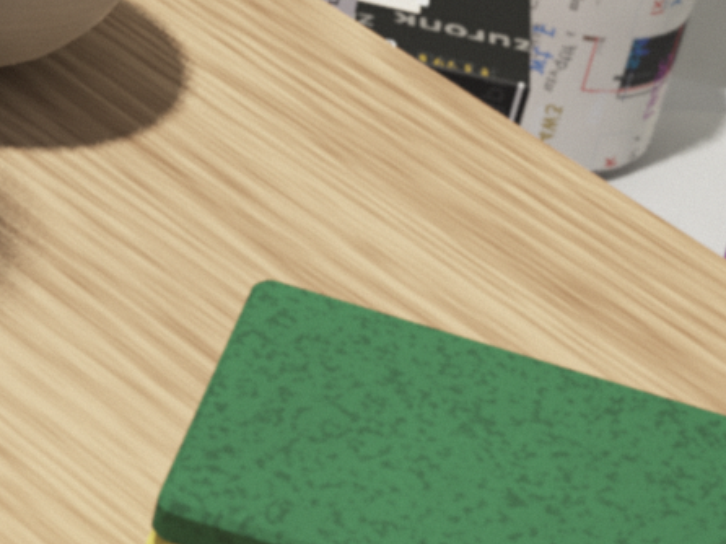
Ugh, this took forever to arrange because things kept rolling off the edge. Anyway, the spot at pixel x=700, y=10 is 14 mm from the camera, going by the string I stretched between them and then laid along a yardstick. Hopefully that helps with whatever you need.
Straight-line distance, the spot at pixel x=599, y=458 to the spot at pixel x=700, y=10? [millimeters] 2570 mm.
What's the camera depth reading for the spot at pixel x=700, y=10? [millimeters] 14 mm can't be right. It looks like about 2935 mm.
